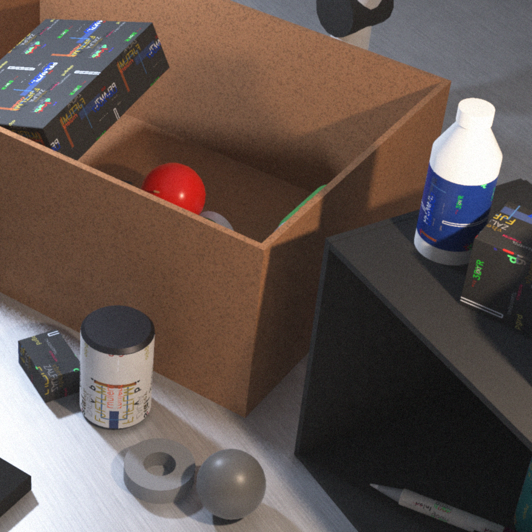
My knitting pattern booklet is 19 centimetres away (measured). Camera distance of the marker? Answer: about 133 centimetres
